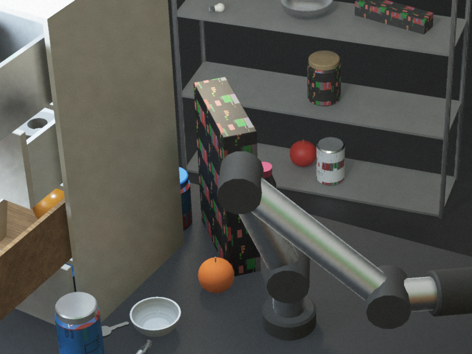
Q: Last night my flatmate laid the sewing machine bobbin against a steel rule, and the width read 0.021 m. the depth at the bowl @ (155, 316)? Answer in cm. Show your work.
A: Real size ≈ 7.9 cm
Edge pixels: (130, 317), (179, 317)
Apparent size = 179 - 130 = 49 px
Focal length ≈ 1420 px
Depth = focal length × real size / apparent size = 1420 × 7.9 / 49 = 228.9 cm
